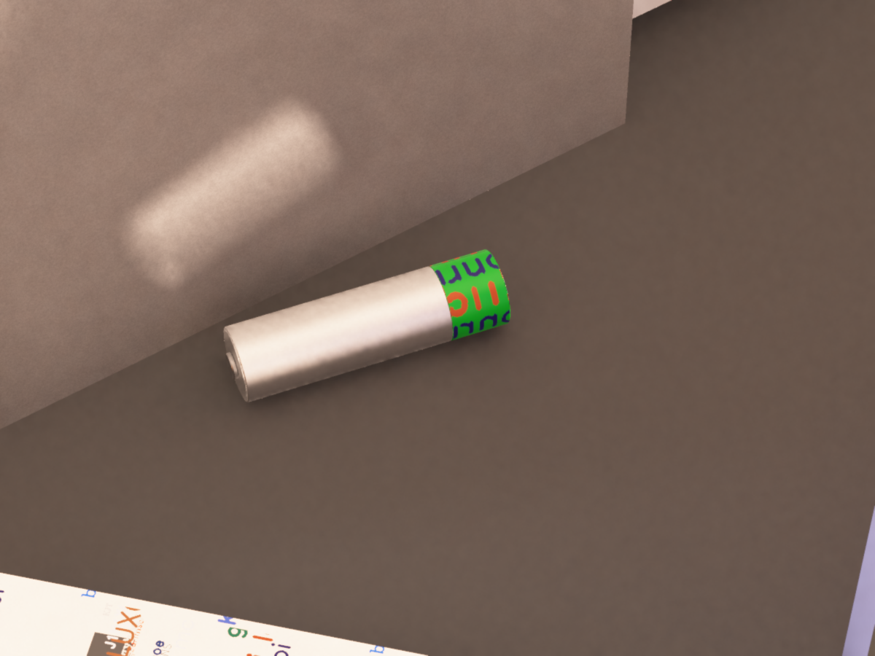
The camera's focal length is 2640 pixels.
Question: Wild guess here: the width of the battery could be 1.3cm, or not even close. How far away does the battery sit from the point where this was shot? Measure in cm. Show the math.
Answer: Physical span ≈ 1.8 cm
Opposite edges: (355, 288), (377, 362)
Span in the image = sqrt((377 - 355)^2 + (362 - 288)^2) = 77 px
Distance = focal length * physical span / span in the image = 2640 * 1.8 / 77 = 61.7 cm
